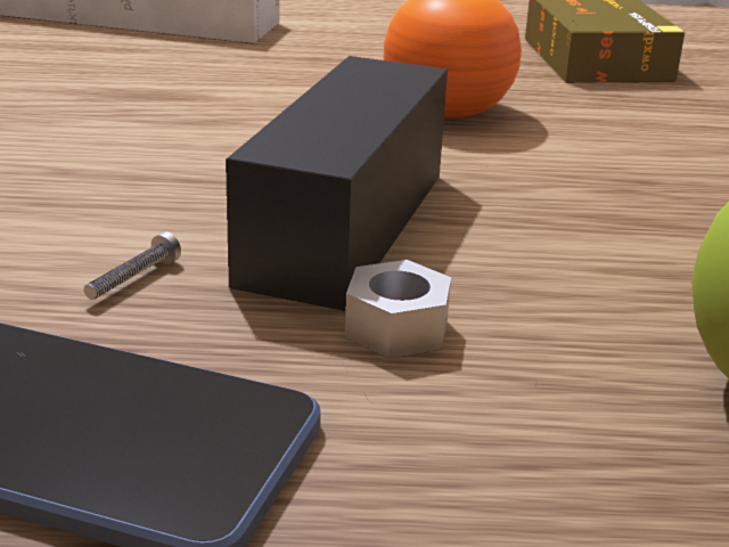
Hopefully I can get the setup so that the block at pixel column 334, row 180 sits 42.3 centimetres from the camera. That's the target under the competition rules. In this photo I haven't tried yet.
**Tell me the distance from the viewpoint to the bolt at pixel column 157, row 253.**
about 38.9 centimetres

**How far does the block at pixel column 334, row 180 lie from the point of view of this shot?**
about 35 centimetres

